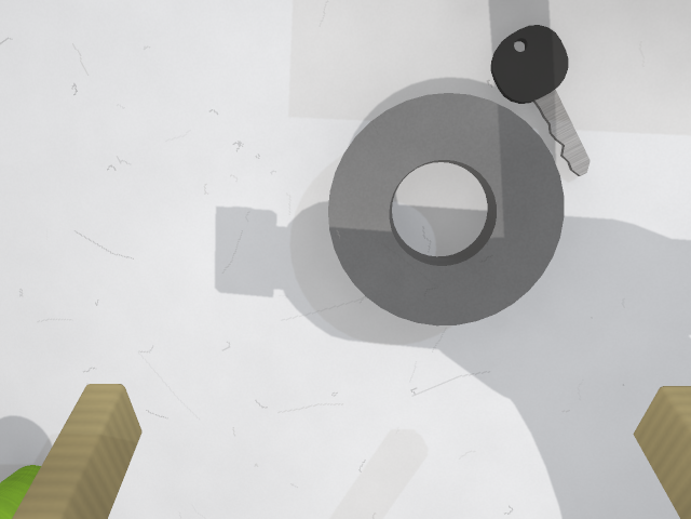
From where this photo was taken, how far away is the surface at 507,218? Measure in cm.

14.3 centimetres

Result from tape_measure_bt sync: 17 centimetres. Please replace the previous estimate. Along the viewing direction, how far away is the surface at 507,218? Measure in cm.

17 centimetres

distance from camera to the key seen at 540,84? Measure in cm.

17.8 centimetres

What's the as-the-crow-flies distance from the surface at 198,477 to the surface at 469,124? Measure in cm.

19.9 centimetres

